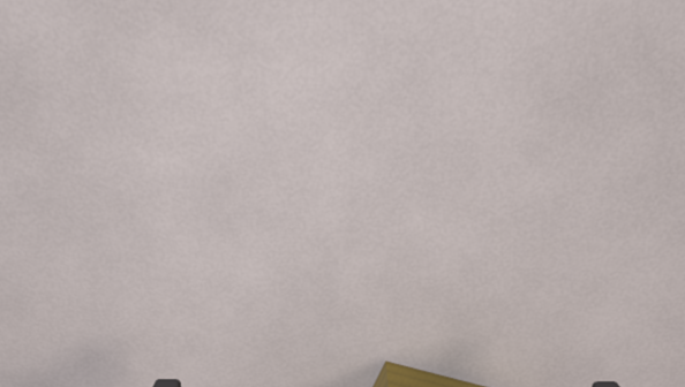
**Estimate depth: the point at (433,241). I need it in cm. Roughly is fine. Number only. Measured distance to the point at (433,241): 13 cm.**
13

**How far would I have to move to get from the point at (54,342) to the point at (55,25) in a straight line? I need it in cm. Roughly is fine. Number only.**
8

